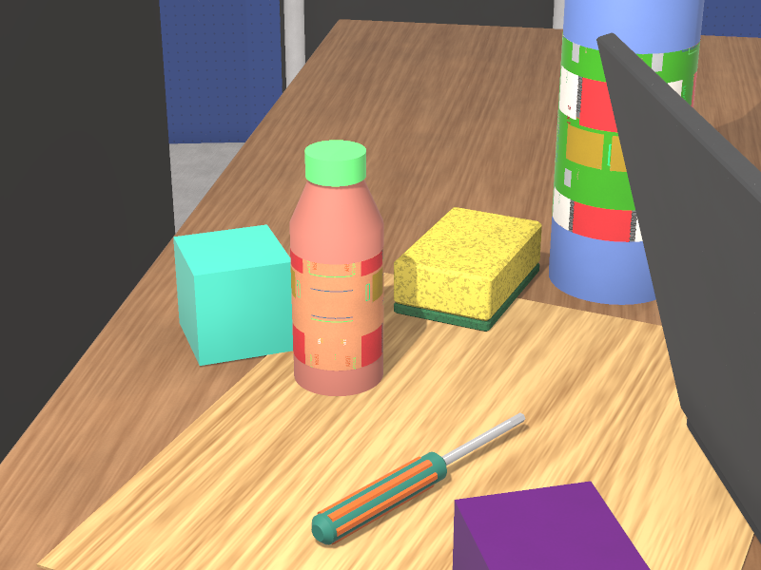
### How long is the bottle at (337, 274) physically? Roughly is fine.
It measures roughly 0.13 meters.

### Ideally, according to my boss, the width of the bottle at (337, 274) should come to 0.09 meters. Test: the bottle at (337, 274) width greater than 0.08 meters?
nope

